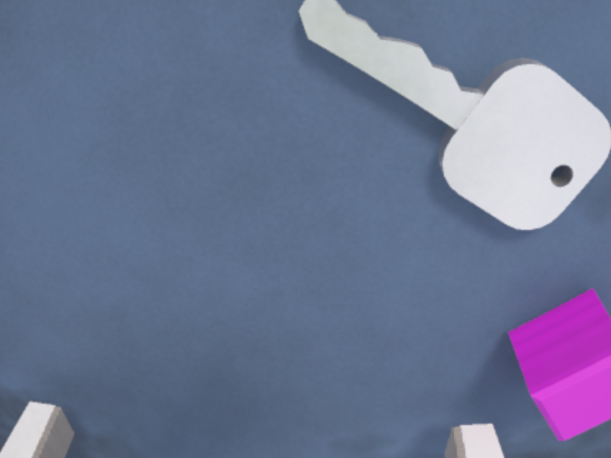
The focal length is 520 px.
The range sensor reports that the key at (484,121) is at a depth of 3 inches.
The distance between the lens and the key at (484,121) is 3 inches.
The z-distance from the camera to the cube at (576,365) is 3 inches.
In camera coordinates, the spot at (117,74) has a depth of 3 inches.
